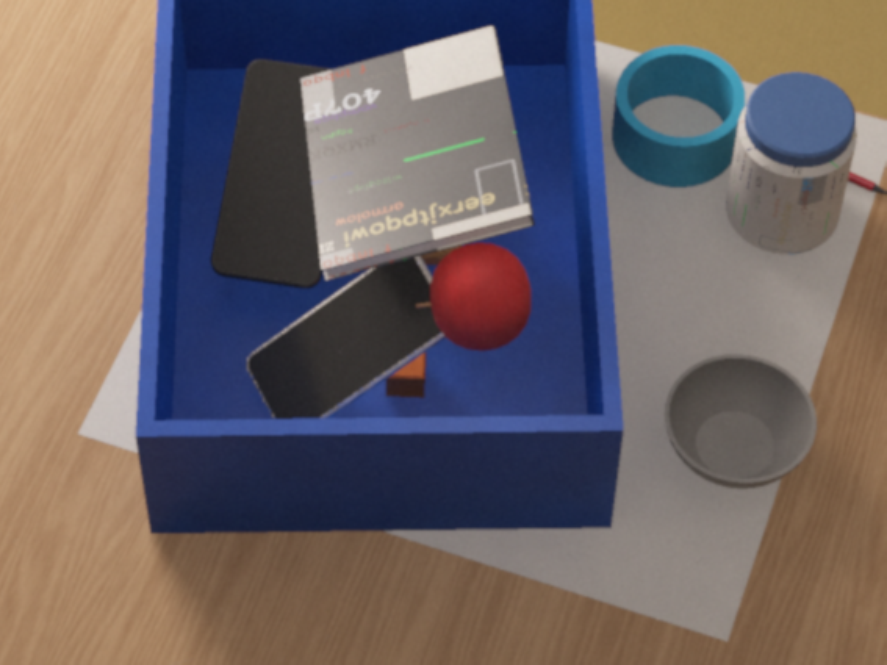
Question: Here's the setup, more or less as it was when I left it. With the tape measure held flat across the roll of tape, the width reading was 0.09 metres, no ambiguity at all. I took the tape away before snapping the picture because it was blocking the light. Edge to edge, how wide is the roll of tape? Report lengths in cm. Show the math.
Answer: Real size = 9.0 cm (given)
So the width is 9.0 cm.
